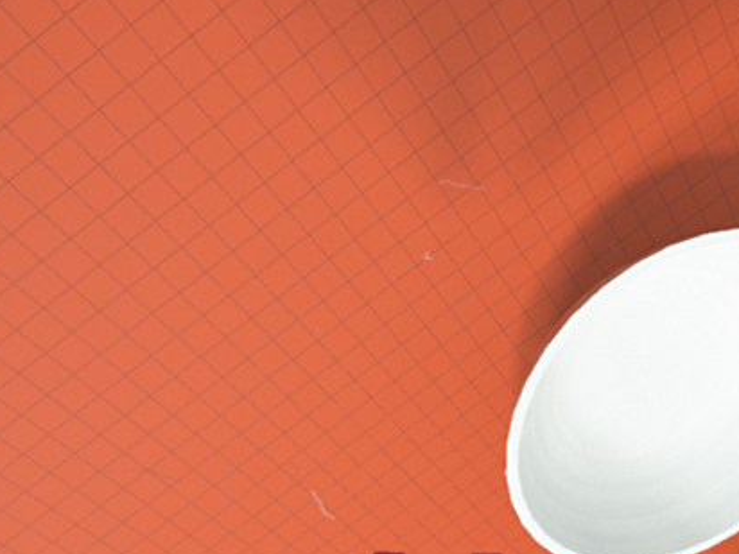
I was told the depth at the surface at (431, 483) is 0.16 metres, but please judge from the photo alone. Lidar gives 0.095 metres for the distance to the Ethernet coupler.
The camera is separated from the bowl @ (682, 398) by 0.229 metres.
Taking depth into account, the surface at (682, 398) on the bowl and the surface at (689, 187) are 0.072 metres apart.
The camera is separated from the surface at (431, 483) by 0.224 metres.
